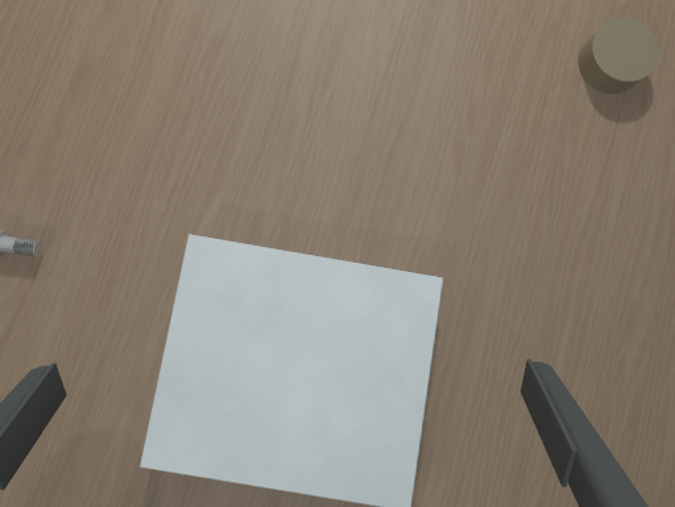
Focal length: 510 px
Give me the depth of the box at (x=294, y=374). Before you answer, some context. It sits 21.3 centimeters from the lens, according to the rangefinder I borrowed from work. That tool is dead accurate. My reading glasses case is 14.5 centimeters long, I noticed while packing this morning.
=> 21.3 centimeters
